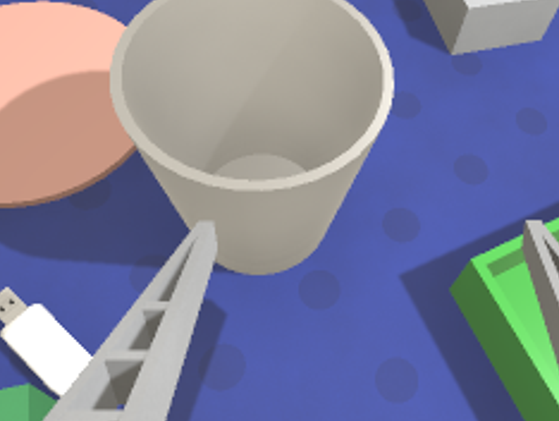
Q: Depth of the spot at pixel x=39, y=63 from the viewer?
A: About 283 millimetres from the camera.
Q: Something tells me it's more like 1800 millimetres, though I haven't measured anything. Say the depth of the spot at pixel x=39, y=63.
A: Roughly 283 millimetres from the viewpoint.
